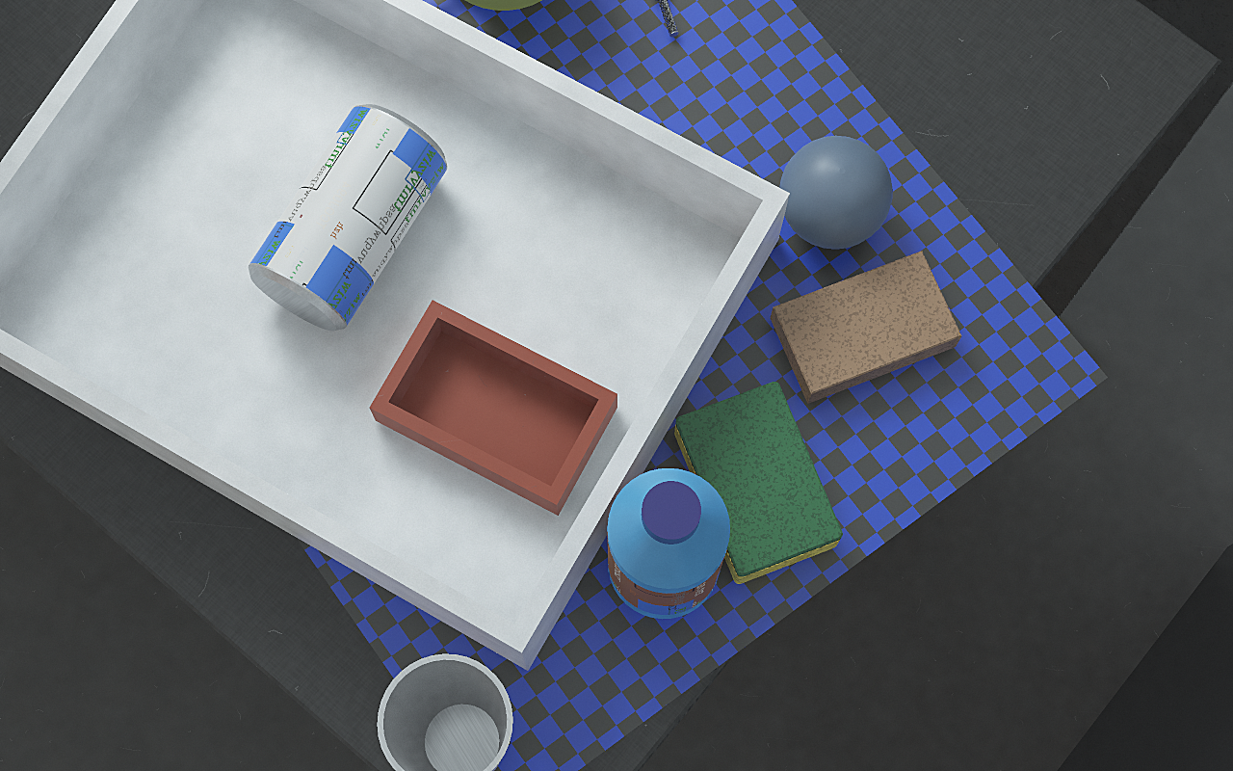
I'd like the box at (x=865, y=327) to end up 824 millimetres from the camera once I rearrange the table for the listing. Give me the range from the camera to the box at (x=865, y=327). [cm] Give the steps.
Physical span ≈ 9.9 cm
Edges: (787, 356), (942, 296)
Span in pixels = √((942 - 787)² + (356 - 296)²) = 166 px
Focal length ≈ 1850 px
Distance from the camera = focal length · physical span / span in pixels = 1850 · 9.9 / 166 = 110.3 cm
